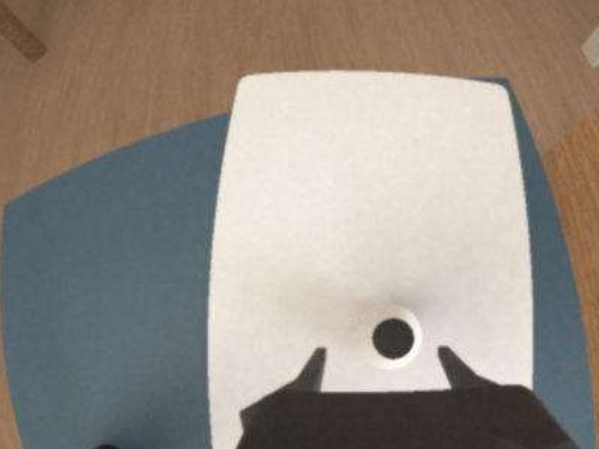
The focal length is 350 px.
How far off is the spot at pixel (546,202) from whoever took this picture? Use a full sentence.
The depth of the spot at pixel (546,202) is 0.351 meters.

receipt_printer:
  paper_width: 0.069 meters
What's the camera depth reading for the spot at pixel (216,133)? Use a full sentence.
The camera is separated from the spot at pixel (216,133) by 0.441 meters.

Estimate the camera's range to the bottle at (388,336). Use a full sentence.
The range from the camera to the bottle at (388,336) is 0.227 meters.

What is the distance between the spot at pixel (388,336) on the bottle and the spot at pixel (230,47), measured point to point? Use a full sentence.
Taking depth into account, the spot at pixel (388,336) on the bottle and the spot at pixel (230,47) are 1.554 meters apart.

